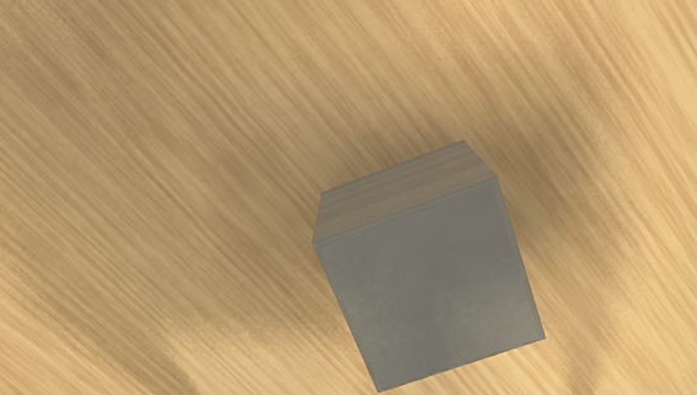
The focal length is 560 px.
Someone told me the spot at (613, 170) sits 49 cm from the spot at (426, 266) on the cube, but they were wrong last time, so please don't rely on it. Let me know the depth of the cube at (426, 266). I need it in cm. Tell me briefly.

Somewhere near 8.6 cm.

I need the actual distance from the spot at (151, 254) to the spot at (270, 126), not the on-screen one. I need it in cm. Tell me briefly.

Around 3.7 cm.

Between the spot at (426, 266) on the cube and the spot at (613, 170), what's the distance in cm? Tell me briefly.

Estimated: 5.1 cm.

